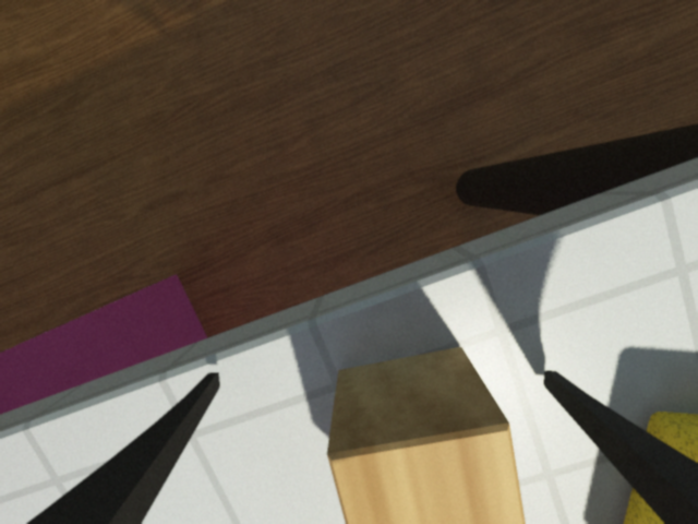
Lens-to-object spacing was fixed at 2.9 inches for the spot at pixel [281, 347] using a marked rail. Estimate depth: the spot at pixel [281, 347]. 2.9 inches
